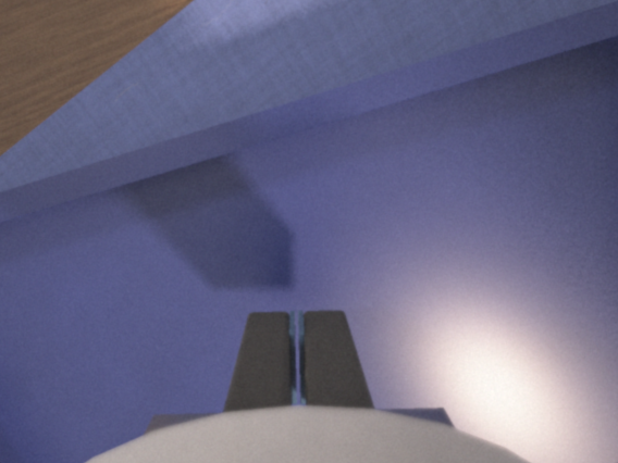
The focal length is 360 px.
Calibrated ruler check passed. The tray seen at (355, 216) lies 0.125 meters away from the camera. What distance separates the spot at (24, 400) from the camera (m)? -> 0.14 m.
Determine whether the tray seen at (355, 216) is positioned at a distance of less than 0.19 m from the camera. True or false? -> True.
